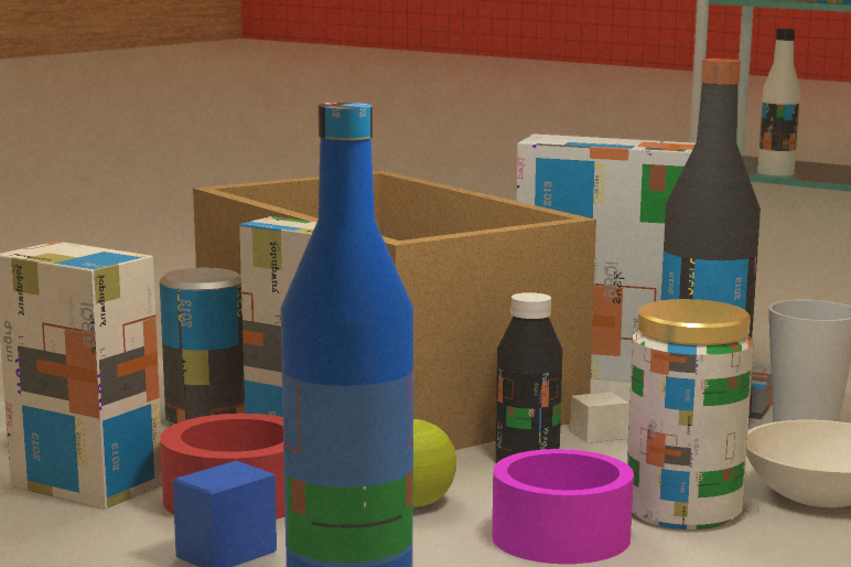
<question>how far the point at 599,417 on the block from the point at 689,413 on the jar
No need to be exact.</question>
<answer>That's roughly 22 cm.</answer>
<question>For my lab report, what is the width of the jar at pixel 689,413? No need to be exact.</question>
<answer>8 cm wide.</answer>
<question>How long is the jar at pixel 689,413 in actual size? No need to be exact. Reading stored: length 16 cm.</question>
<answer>16 cm end to end.</answer>
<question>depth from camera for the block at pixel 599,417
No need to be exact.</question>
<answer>The camera is 130 cm from the block at pixel 599,417.</answer>
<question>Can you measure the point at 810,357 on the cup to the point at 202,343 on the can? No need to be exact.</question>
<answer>48 cm</answer>
